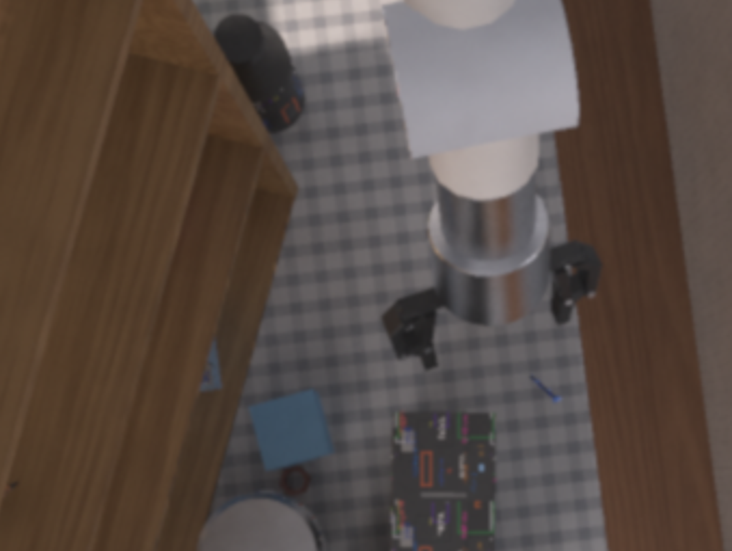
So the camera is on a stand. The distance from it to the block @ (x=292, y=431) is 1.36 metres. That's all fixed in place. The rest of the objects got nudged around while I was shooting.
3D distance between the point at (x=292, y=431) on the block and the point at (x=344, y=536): 0.12 metres
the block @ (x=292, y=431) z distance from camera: 1.36 metres
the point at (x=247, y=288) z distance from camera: 1.43 metres
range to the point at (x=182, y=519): 1.4 metres
